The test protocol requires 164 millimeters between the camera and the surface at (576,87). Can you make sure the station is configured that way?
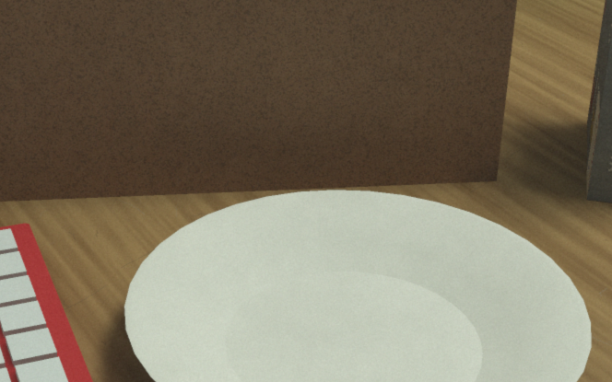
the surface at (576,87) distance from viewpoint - 714 millimeters
